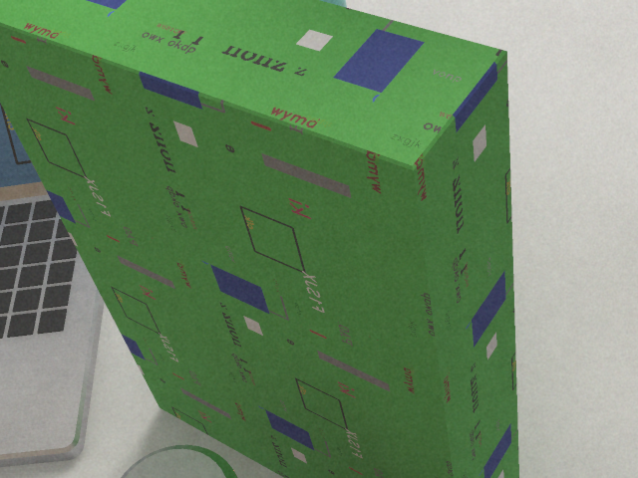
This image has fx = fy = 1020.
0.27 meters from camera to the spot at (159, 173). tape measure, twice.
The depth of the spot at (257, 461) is 0.398 meters.
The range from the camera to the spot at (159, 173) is 0.27 meters.
